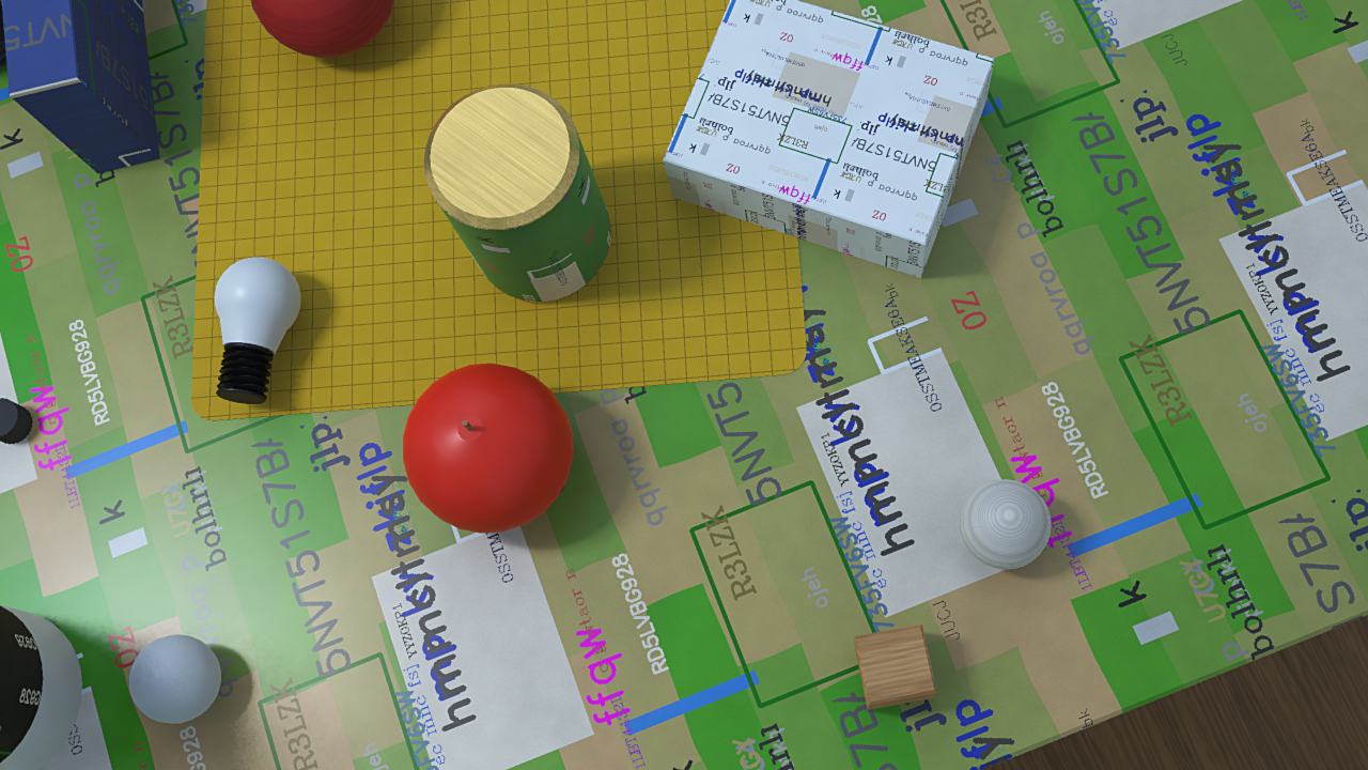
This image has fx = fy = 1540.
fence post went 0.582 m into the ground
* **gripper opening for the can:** 0.07 m
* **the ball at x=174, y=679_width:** 0.042 m
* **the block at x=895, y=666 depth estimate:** 0.709 m
